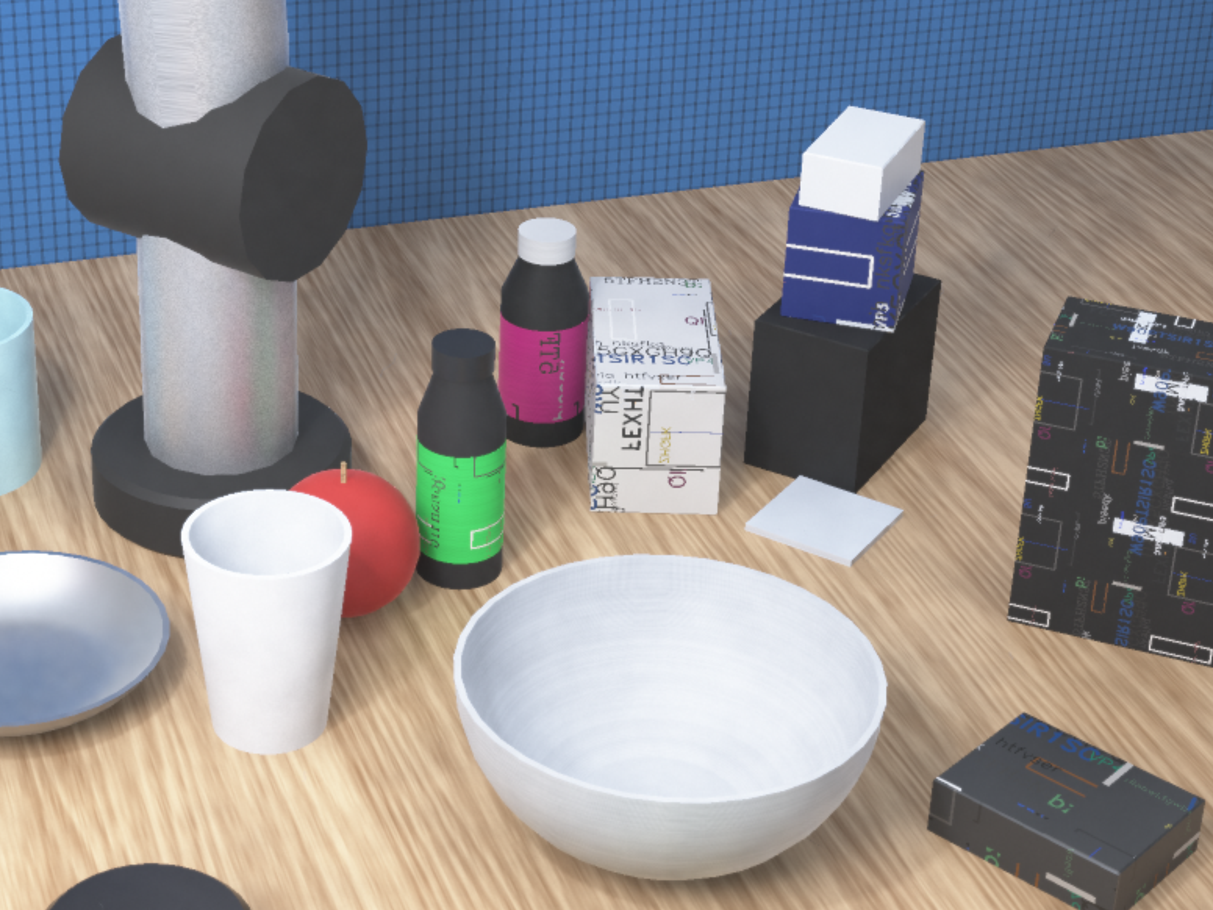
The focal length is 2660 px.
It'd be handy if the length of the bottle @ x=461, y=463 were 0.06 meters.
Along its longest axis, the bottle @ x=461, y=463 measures 0.13 meters.
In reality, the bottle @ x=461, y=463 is 0.04 meters wide.
